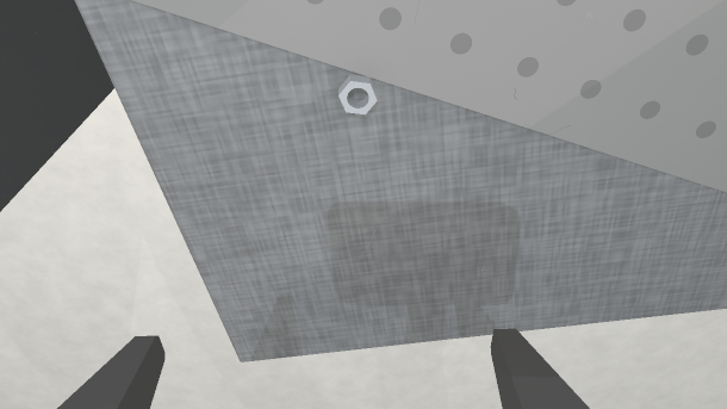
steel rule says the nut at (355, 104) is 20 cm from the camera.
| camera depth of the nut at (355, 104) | 20 cm. |
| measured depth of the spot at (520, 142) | 21.5 cm. |
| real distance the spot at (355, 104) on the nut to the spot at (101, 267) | 128.7 cm. |
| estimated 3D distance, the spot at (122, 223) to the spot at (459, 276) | 113.3 cm. |
